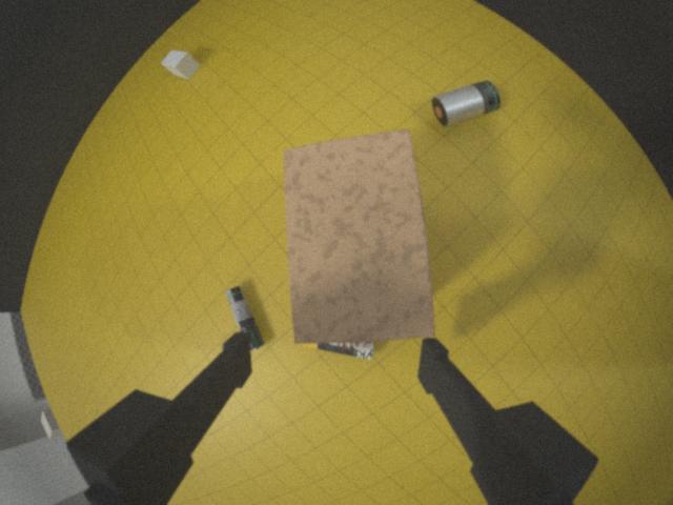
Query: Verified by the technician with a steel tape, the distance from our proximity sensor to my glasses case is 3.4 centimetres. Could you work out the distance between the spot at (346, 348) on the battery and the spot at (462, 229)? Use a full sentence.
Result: The distance from the spot at (346, 348) on the battery to the spot at (462, 229) is 11.5 centimetres.
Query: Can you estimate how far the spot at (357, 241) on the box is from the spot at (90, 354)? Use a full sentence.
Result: The distance from the spot at (357, 241) on the box to the spot at (90, 354) is 42.7 centimetres.
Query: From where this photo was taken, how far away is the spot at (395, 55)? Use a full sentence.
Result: Seen from the camera, the spot at (395, 55) lies at a depth of 20.2 centimetres.
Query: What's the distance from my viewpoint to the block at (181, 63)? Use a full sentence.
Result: The block at (181, 63) sits 23.2 centimetres from the camera.
